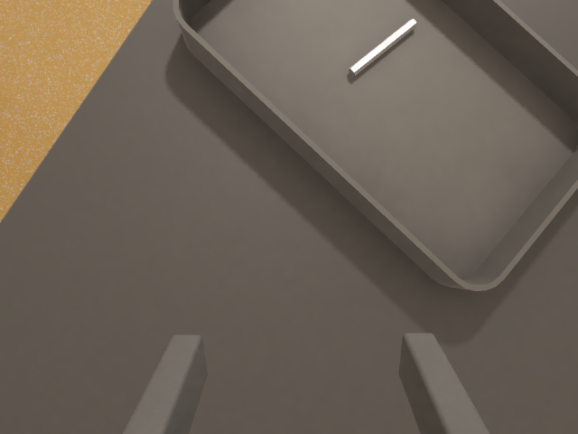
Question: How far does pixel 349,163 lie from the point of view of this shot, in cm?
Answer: Approx. 25.5 centimetres

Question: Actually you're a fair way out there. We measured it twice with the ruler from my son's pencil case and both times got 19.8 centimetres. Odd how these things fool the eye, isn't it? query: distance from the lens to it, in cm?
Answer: 19.8 centimetres

